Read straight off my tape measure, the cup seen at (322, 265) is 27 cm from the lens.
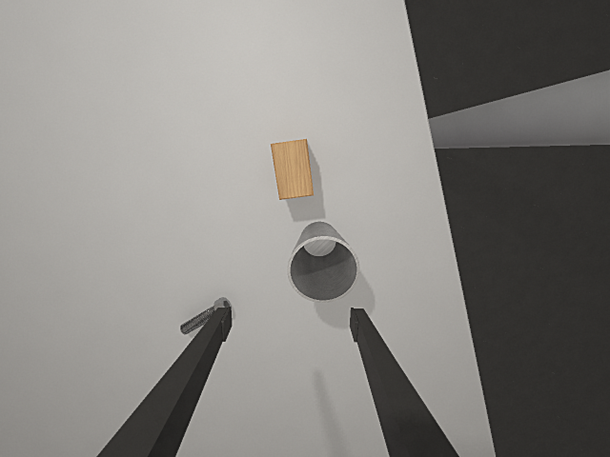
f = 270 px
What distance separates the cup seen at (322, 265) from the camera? 27 cm, going by the figure you gave.
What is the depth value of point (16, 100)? 25 cm.
